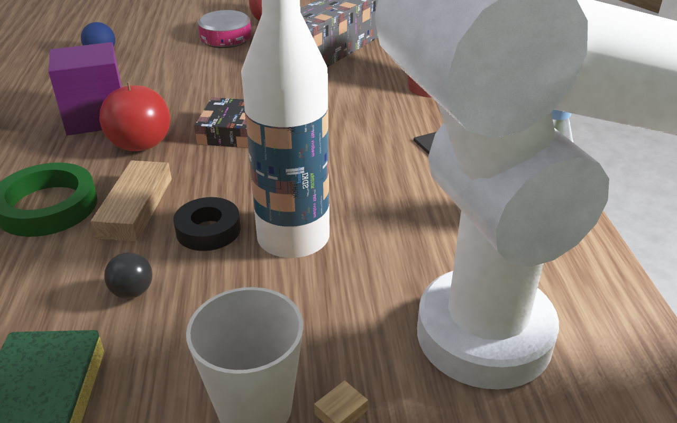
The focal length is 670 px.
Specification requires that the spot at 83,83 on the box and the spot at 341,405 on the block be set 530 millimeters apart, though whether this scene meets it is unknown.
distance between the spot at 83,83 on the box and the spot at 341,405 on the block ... 546 millimeters
